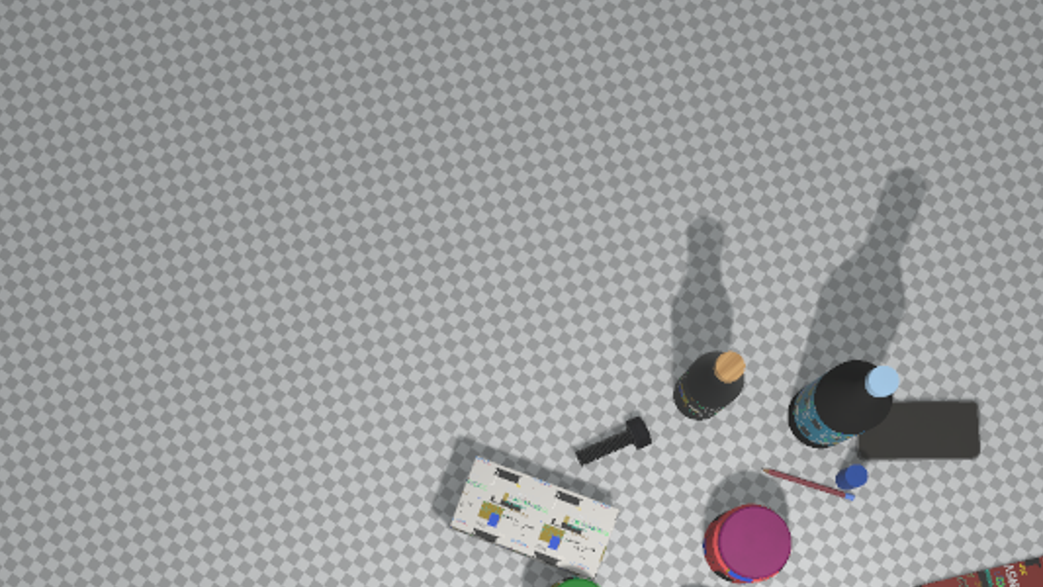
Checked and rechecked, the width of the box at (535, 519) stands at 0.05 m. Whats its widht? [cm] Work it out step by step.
Real span = 5.0 cm (as stated)
So the width is 5.0 cm.
